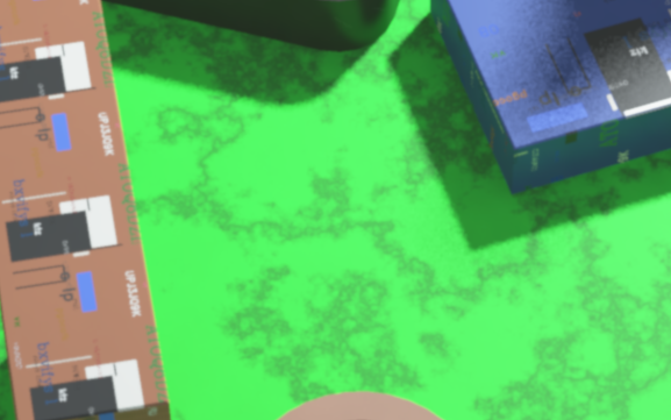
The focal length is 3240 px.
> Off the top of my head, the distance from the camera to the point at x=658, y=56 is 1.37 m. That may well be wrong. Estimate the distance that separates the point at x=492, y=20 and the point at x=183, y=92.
About 0.153 m
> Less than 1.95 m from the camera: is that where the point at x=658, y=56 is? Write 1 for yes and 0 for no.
1
